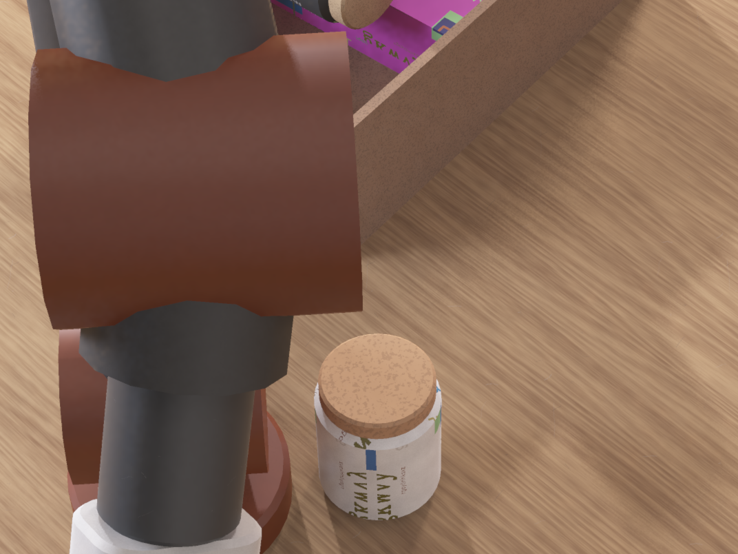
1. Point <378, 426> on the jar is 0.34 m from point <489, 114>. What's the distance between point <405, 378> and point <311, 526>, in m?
0.116
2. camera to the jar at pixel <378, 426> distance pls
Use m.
1.186
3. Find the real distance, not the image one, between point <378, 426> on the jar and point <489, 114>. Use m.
0.34
